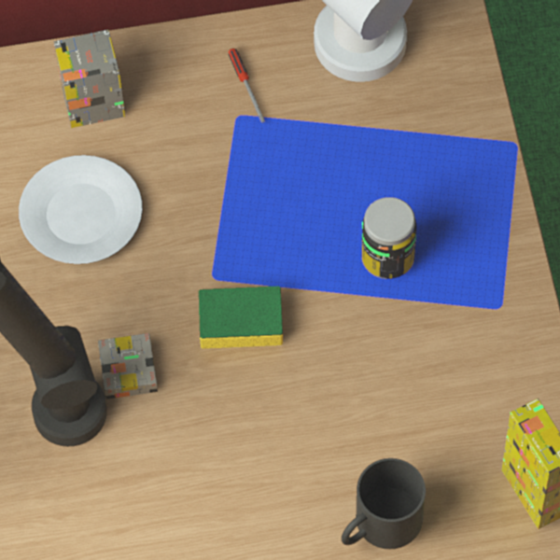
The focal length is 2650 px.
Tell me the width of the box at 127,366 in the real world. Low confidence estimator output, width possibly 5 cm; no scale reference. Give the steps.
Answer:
Depth ≈ 342.0 cm
Edge pixels: (102, 369), (153, 362)
Span in the image = sqrt((153 - 102)^2 + (369 - 362)^2) = 51 px
Real span = depth * span in the image / focal length = 342.0 * 51 / 2650 = 6.6 cm
